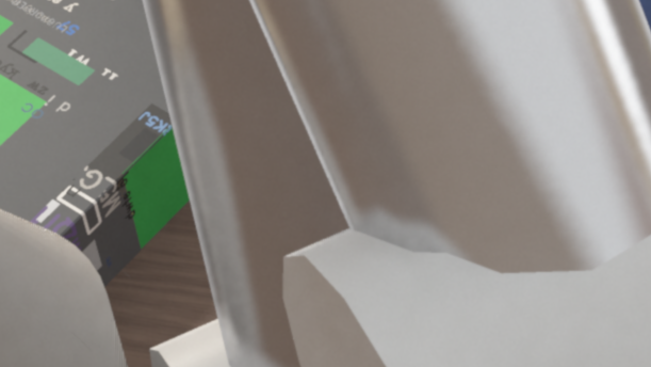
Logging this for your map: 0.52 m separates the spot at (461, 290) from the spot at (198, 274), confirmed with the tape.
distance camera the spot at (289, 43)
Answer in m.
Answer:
0.4 m
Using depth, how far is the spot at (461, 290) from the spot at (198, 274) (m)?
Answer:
0.52 m
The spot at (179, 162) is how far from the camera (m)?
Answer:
0.903 m
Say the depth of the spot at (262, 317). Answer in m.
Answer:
0.555 m
